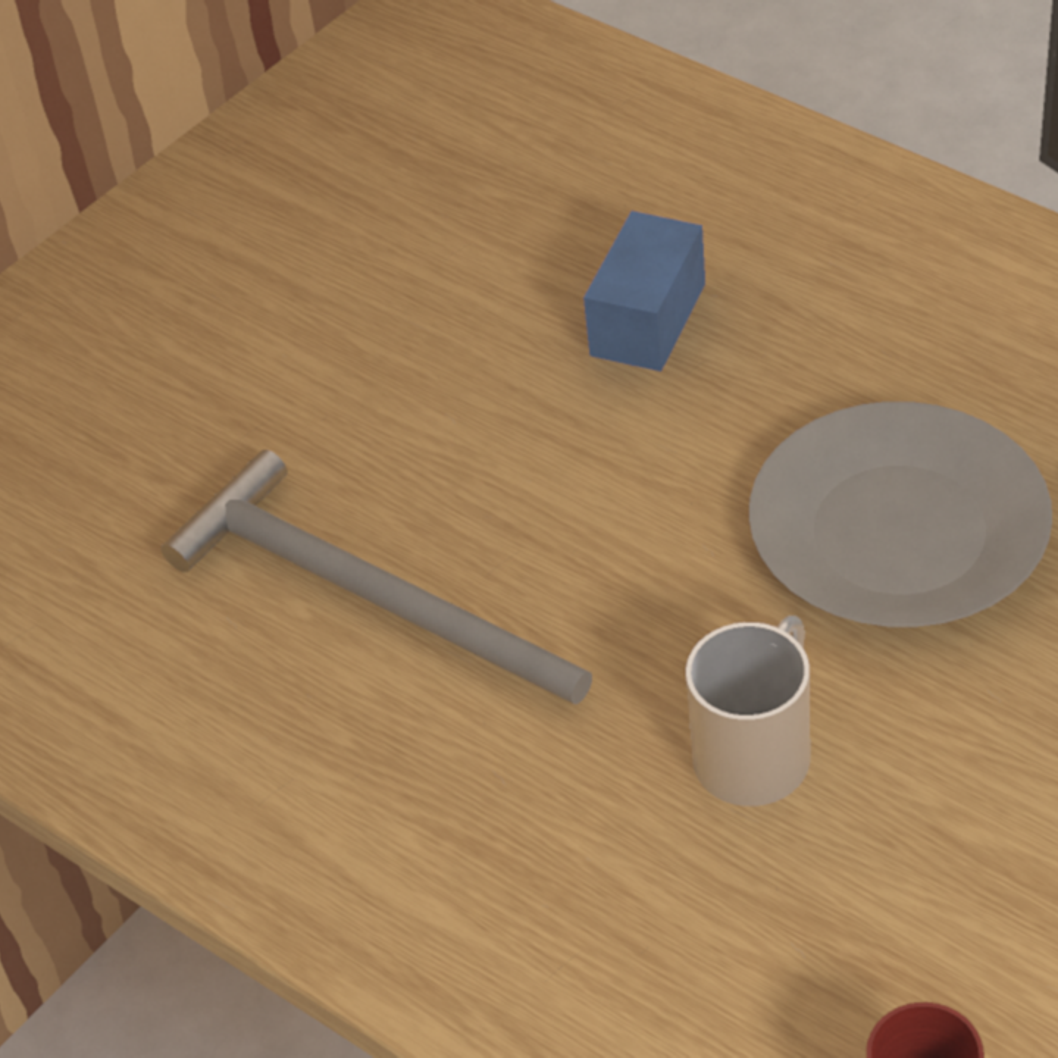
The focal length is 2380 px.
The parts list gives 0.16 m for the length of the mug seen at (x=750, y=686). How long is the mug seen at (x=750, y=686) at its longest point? 0.16 m, as you mentioned.
